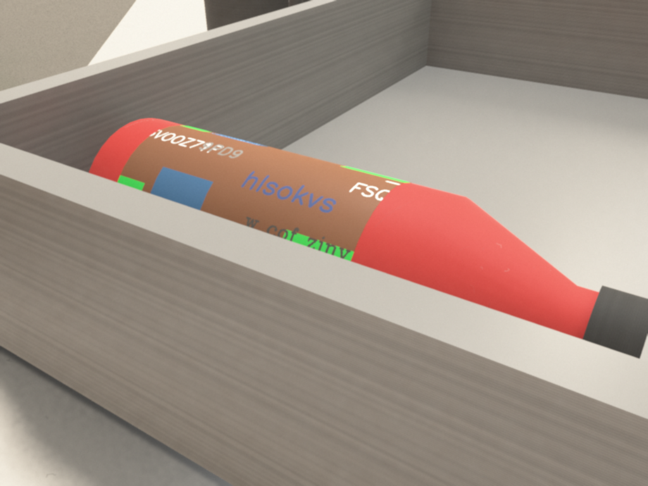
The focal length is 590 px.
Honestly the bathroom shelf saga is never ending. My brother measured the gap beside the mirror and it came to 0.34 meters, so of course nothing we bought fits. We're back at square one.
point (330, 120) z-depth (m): 0.379
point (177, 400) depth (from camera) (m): 0.153
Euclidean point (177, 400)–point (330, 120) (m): 0.259
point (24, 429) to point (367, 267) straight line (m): 0.128
